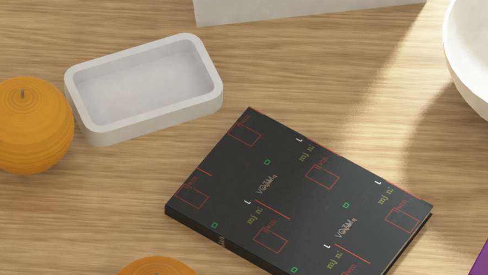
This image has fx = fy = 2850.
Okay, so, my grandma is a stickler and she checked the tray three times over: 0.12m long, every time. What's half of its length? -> 0.06m.
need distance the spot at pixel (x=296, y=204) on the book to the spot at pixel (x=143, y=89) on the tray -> 0.17m.
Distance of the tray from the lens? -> 2.29m.
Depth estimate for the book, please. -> 2.21m.
